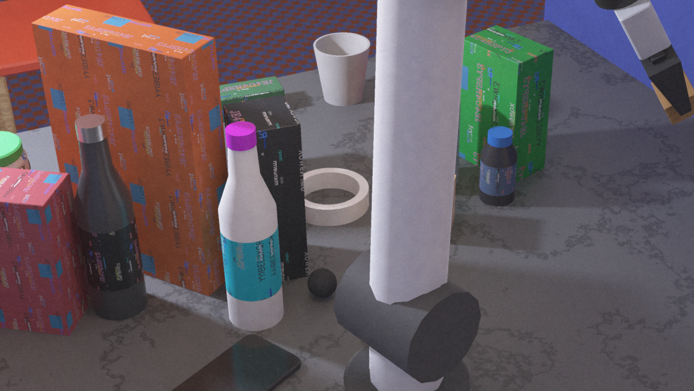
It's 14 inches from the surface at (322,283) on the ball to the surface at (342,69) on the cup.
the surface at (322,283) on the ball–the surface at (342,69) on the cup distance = 14 inches.
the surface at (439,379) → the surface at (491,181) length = 11.6 inches.
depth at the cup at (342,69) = 48.8 inches.
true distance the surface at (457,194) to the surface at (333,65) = 9 inches.
